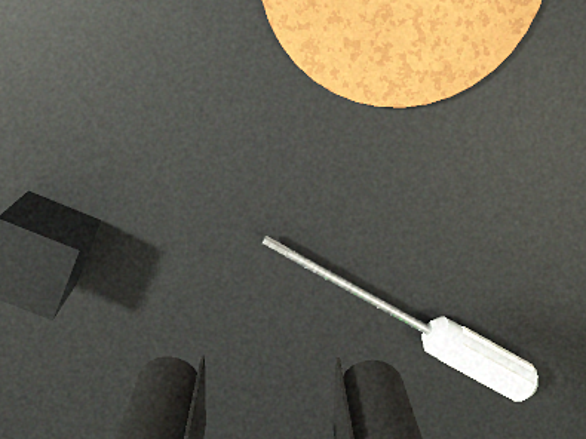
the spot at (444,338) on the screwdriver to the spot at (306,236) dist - 2.5 inches
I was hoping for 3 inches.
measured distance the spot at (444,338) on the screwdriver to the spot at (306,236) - 2.5 inches
